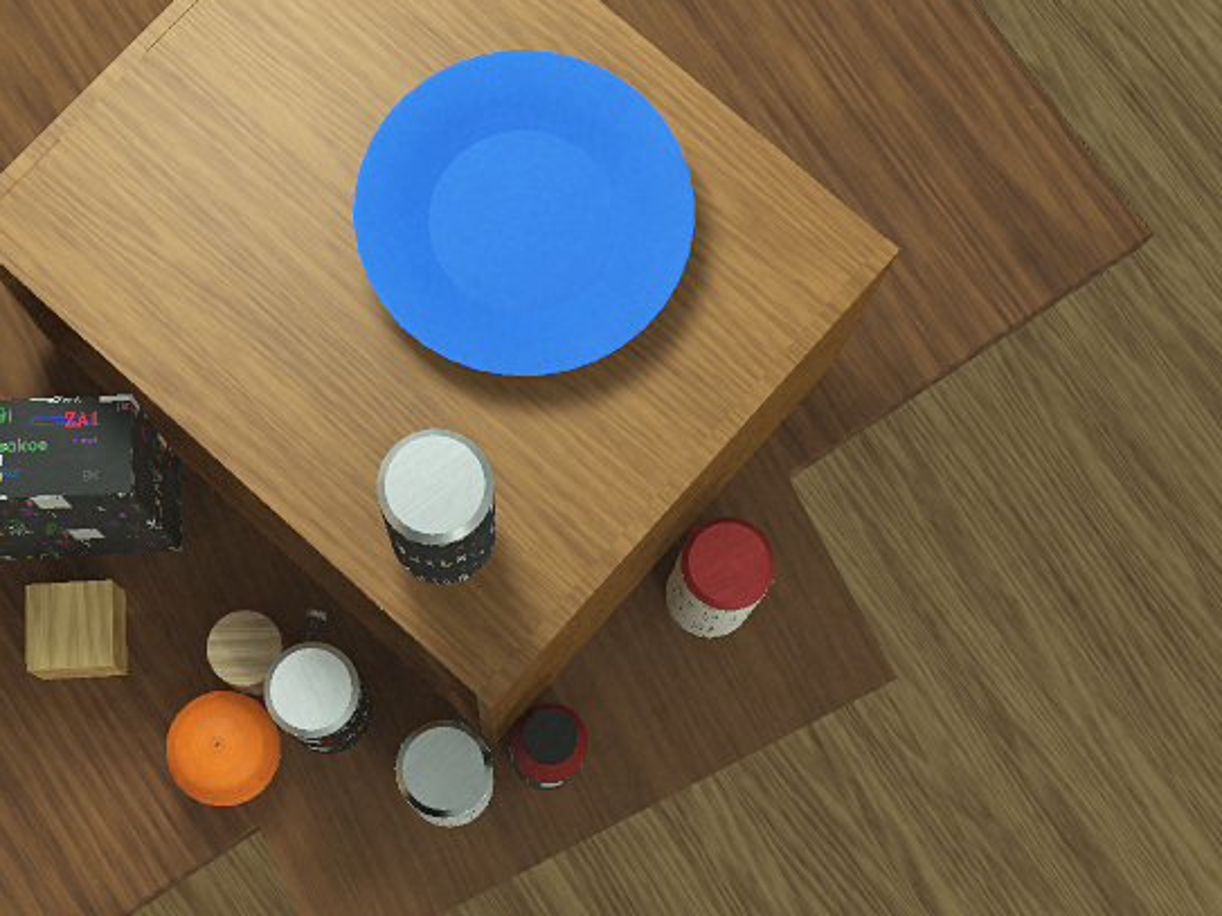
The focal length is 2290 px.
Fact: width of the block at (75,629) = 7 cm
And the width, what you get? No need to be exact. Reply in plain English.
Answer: 7 cm, as you mentioned.
